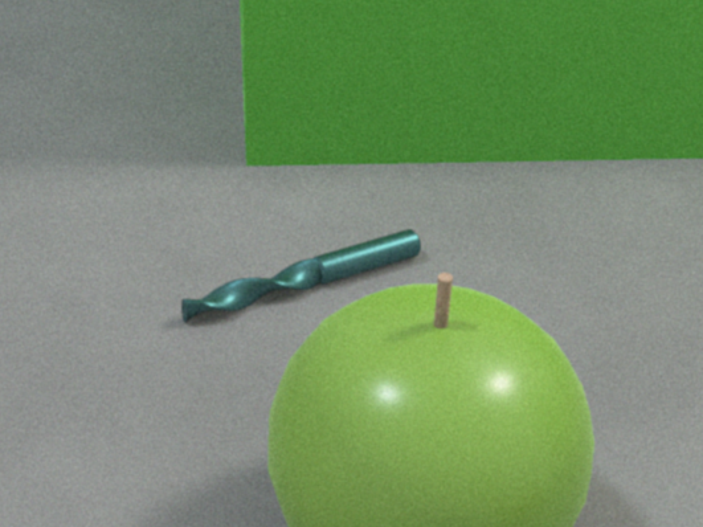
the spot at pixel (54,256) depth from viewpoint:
0.313 meters
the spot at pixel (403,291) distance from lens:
0.215 meters
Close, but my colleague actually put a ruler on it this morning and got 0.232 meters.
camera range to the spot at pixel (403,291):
0.232 meters
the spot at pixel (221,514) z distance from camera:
0.259 meters
